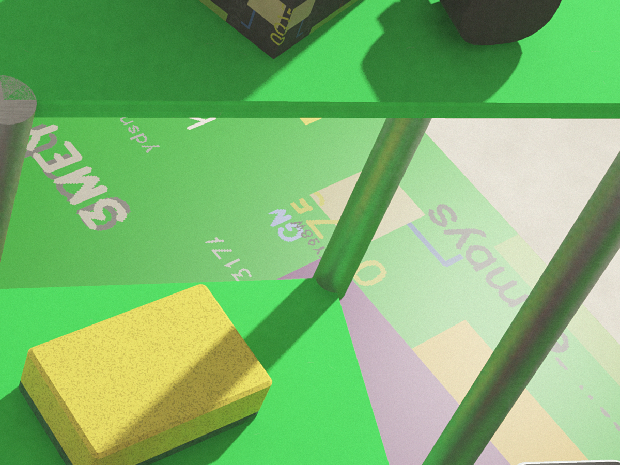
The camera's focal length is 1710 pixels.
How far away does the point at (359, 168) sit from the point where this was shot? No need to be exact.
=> Approx. 102 cm.
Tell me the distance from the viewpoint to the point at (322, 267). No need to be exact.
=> Approx. 94 cm.
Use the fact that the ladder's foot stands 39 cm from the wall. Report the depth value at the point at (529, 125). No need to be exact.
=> Approx. 229 cm.
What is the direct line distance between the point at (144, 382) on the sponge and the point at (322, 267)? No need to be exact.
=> Approx. 15 cm.
